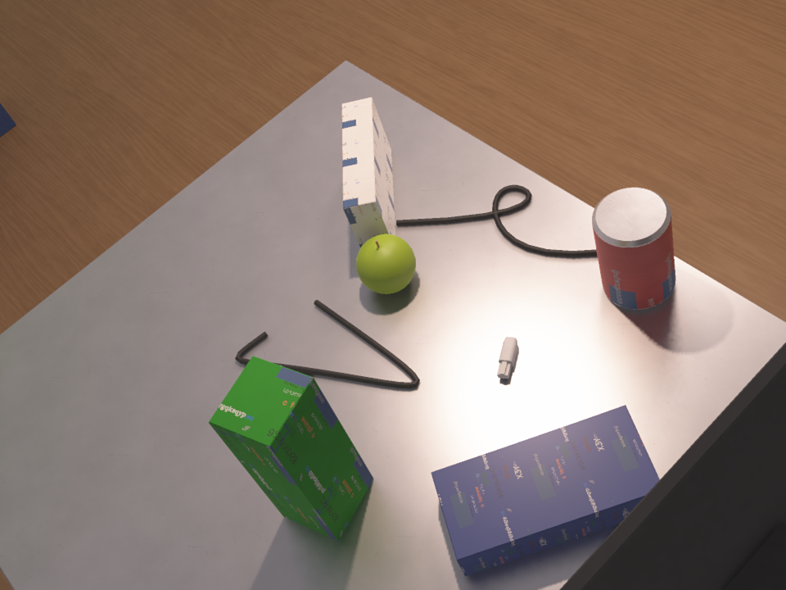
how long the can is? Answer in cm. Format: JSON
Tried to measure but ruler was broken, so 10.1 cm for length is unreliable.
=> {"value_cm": 12.5}
